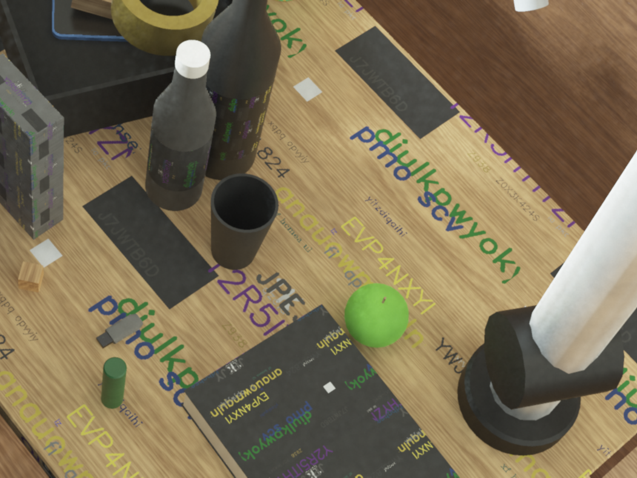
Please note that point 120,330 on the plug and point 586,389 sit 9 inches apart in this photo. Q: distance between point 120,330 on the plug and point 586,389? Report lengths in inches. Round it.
9 inches
